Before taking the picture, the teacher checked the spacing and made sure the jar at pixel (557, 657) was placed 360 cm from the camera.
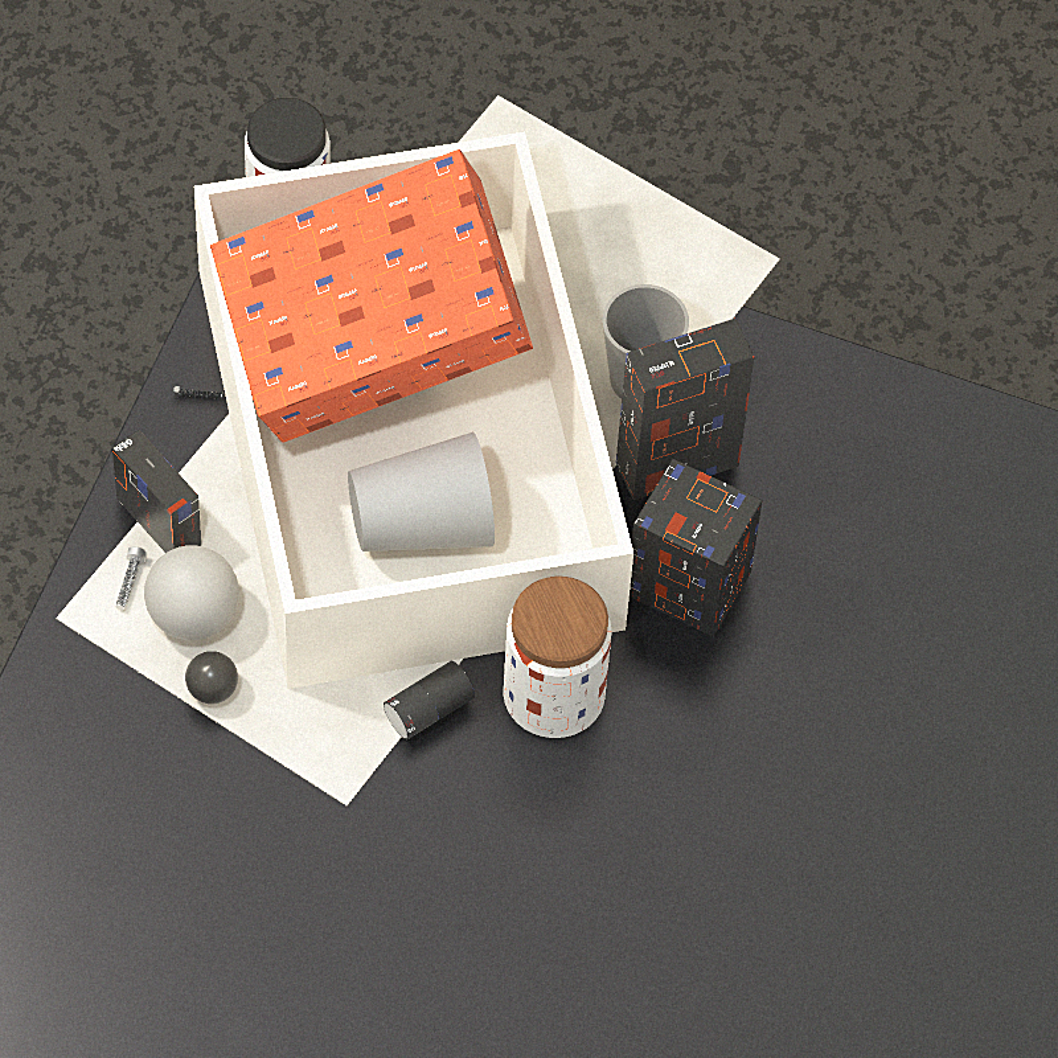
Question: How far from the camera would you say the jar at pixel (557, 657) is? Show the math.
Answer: Depth ≈ 360.0 cm (your figure)
No estimate is needed, so the answer is 360.0 cm.
